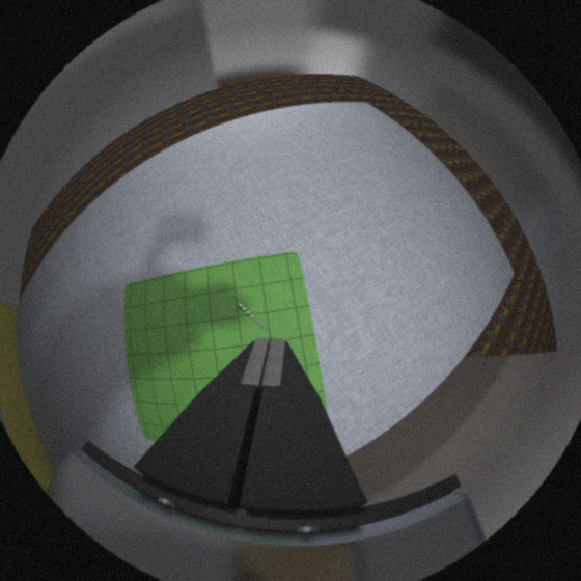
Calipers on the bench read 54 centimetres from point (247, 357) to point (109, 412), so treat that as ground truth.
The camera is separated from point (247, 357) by 11.5 centimetres.
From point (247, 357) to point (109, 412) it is 54 centimetres.
